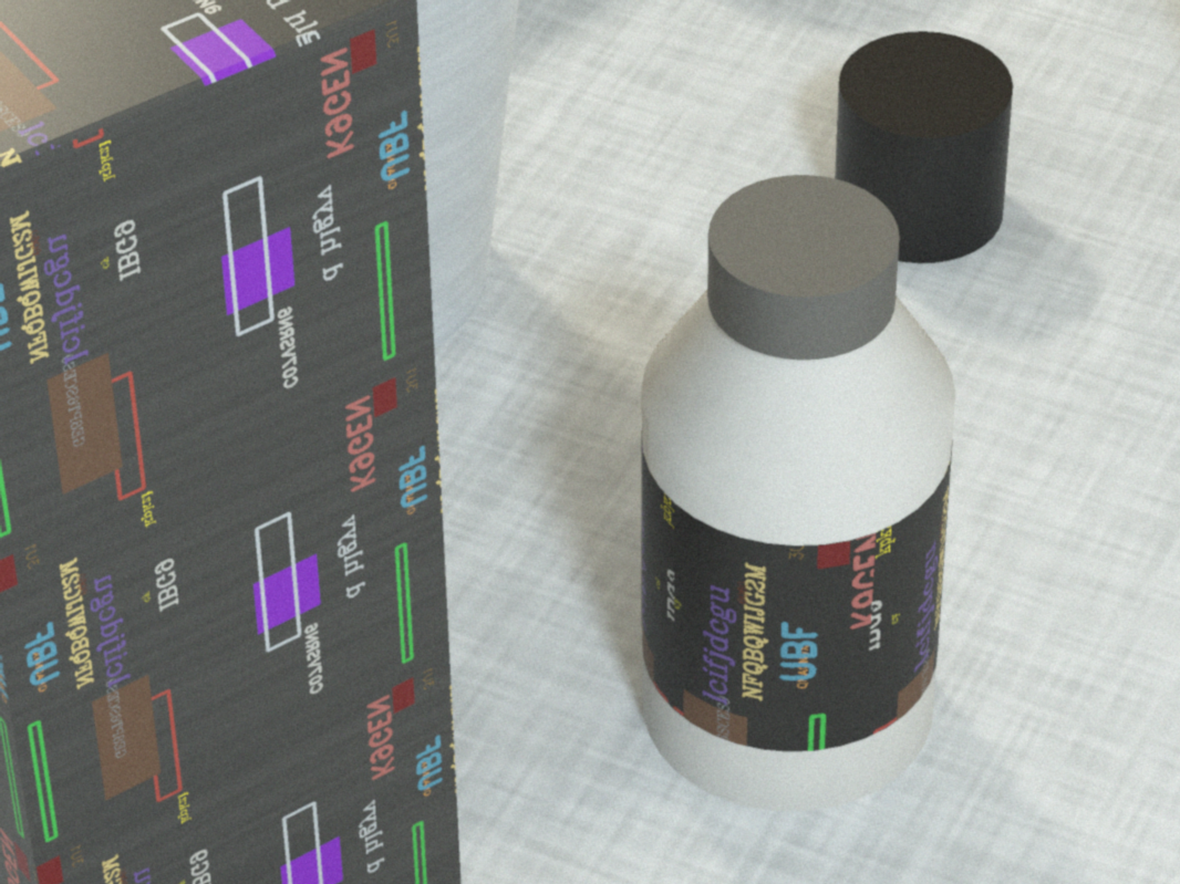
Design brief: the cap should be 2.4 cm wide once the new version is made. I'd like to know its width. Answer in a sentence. For the cap, the width is 3.3 cm.
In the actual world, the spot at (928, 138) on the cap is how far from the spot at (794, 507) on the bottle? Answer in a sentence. The segment joining the spot at (928, 138) on the cap and the spot at (794, 507) on the bottle has a length of 15.3 cm.
